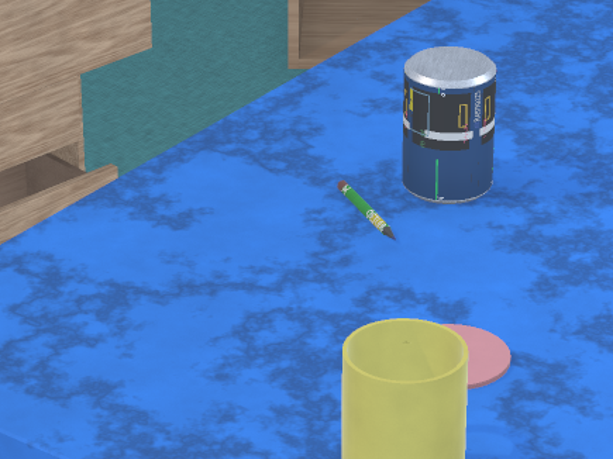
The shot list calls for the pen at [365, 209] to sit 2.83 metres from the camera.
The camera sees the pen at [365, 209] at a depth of 2.12 metres.
